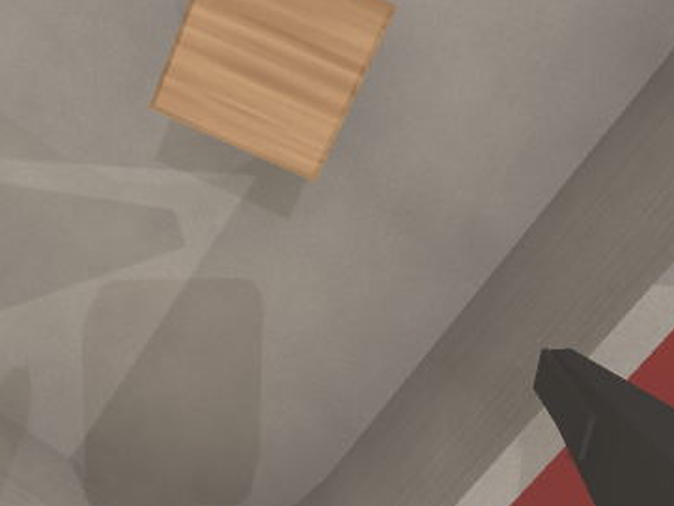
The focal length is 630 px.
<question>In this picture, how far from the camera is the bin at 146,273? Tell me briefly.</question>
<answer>Close to 0.152 m.</answer>
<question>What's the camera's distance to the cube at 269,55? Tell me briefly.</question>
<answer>I'd estimate 0.105 m.</answer>
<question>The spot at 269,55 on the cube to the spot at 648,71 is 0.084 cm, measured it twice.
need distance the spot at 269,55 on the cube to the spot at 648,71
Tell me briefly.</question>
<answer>About 0.084 m, going by the photo. Is 0.084 cm a typo?</answer>
